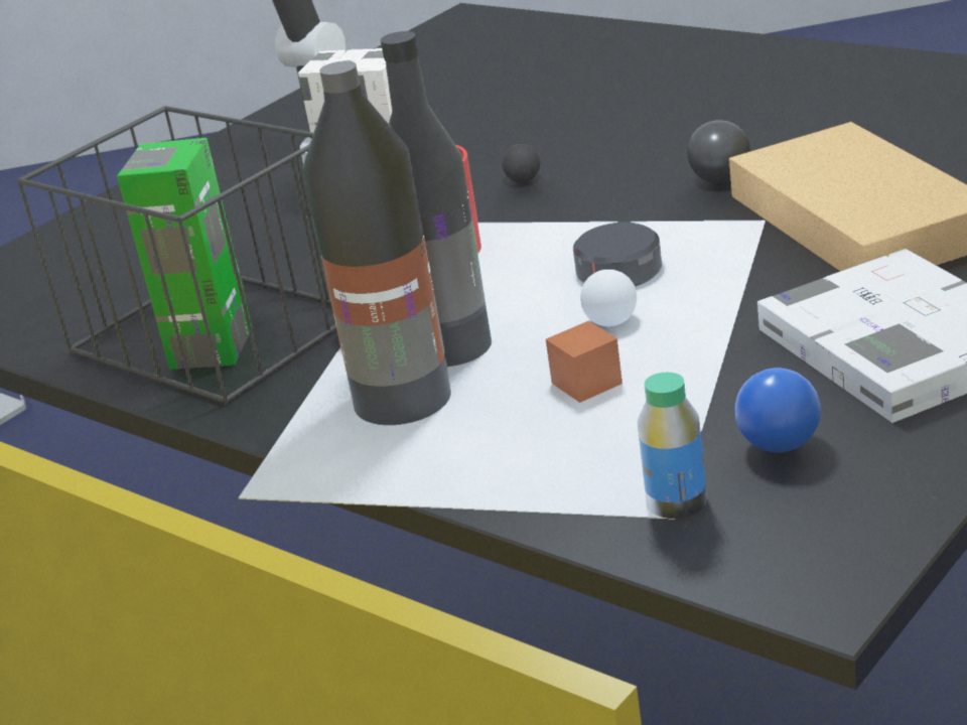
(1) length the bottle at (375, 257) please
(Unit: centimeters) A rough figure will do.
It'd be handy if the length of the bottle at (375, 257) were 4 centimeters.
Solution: 32
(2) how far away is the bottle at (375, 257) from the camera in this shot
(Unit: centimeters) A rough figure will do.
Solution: 136
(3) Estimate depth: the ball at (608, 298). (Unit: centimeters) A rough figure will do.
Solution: 151
